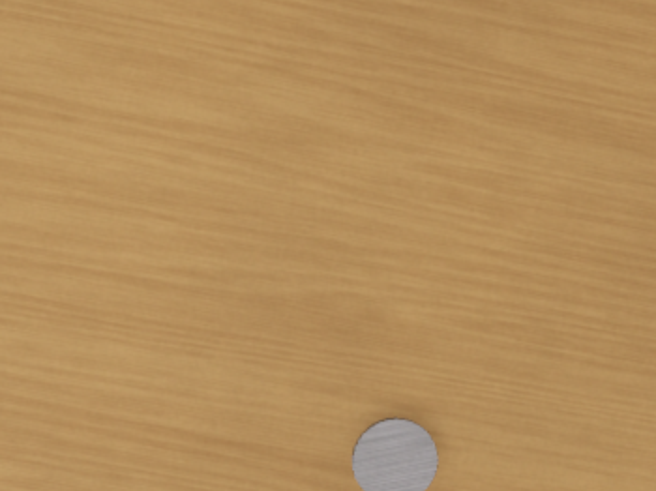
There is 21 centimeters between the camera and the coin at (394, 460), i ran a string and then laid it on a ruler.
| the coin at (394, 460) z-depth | 21 centimeters |
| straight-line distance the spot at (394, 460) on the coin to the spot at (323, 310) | 3.8 centimeters |
